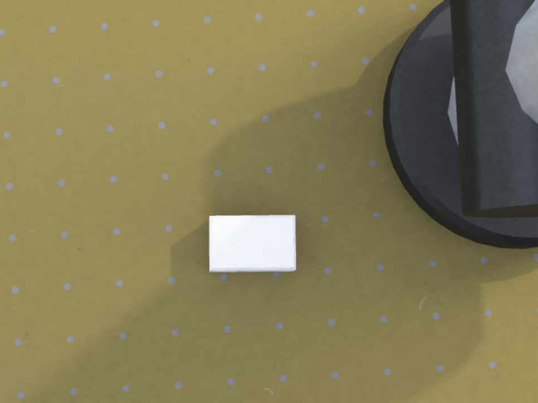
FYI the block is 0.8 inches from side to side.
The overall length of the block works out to 1.2 inches.
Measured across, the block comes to 0.8 inches.
